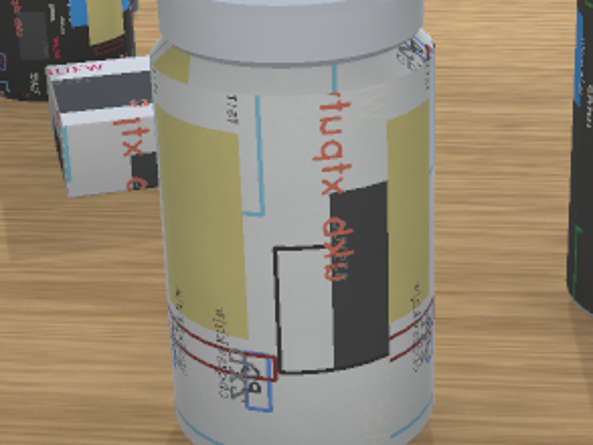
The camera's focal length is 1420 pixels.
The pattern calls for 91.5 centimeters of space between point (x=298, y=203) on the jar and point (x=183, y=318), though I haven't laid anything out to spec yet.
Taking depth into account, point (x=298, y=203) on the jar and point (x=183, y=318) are 5.2 centimeters apart.
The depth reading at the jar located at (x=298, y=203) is 33.6 centimeters.
